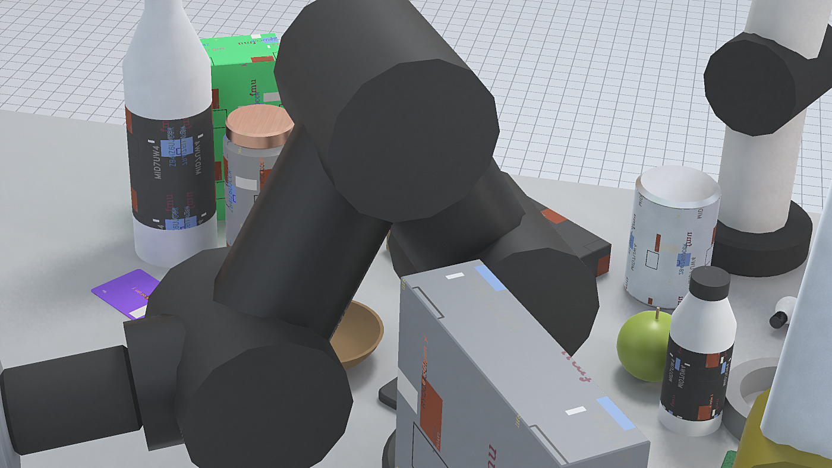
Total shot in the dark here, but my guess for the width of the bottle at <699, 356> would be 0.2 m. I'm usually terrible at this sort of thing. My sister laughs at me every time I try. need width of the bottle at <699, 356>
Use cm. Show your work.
Distance from the camera ≈ 121.4 cm
Endpoints: (667, 346), (731, 355)
Size in the image = √((731 − 667)² + (355 − 346)²) = 65 px
Focal length ≈ 1580 px
Actual size = distance from the camera × size in the image ÷ focal length = 121.4 × 65 ÷ 1580 = 5.0 cm
